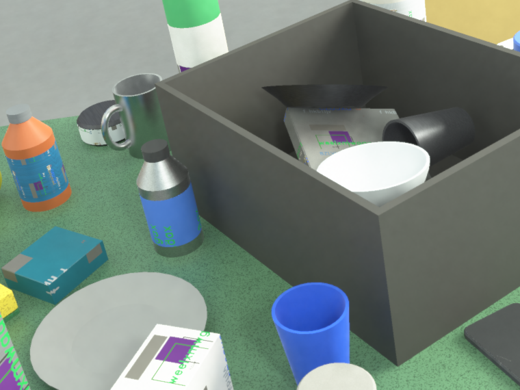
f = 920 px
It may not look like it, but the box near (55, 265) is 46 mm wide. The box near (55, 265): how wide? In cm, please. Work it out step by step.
True size ≈ 4.6 cm (given)
There's nothing to calculate: the width is 4.6 cm.
